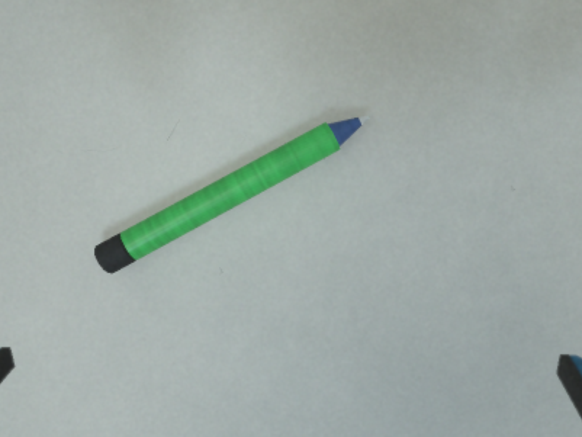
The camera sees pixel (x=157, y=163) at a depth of 21.5 cm.
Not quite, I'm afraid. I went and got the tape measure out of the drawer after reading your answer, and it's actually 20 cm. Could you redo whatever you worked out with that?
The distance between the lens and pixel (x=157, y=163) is 20 cm.
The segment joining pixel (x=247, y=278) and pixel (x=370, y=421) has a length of 6.4 cm.
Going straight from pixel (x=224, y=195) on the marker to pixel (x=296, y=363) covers 6.2 cm.
